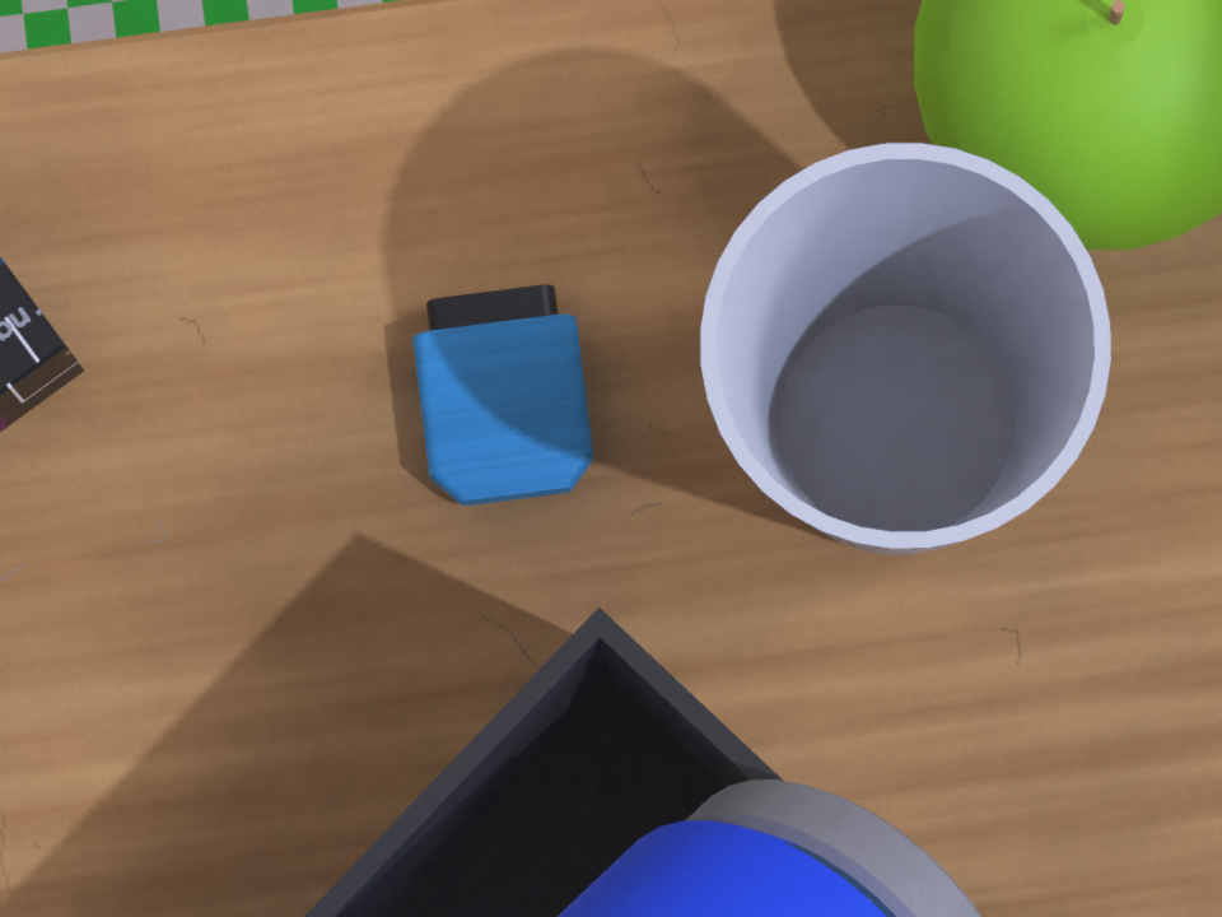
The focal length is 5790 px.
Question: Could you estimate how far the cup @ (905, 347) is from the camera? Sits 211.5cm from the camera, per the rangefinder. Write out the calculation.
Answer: Depth = 211.5 cm, as given
No estimate is needed, so the answer is 211.5 cm.
